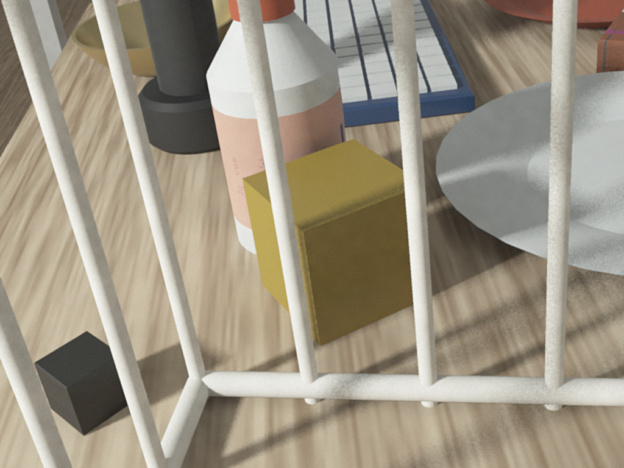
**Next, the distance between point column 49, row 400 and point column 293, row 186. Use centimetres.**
13.4 cm.

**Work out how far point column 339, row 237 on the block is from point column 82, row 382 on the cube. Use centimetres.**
11.5 cm.

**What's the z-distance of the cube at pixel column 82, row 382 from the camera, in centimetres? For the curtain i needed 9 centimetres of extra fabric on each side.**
33.4 cm.

